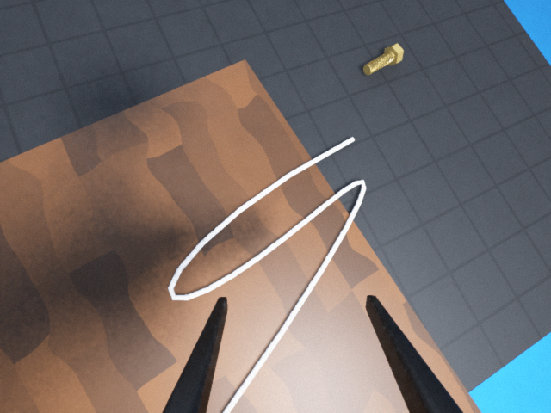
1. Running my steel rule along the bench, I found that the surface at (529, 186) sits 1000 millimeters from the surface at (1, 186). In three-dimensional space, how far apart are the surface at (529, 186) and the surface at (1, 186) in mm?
1000
